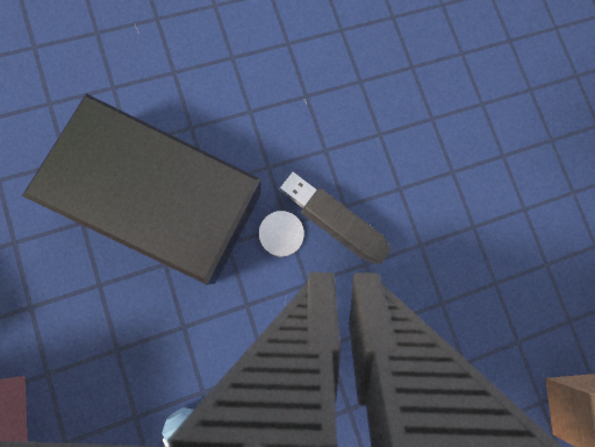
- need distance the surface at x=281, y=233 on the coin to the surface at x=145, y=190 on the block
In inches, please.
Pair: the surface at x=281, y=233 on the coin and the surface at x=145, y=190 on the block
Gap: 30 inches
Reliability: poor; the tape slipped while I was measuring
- ~2 inches
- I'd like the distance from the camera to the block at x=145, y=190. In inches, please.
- ~5 inches
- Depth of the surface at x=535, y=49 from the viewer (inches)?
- ~7 inches
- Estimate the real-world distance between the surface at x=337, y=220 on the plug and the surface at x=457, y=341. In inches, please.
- ~3 inches
